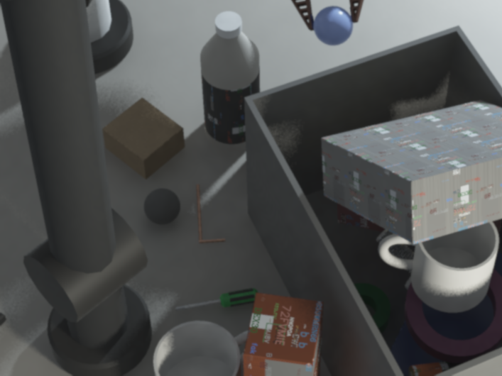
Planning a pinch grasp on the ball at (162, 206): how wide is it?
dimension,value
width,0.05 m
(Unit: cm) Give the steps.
Real span = 5.0 cm, as given
Answer: 5.0 cm
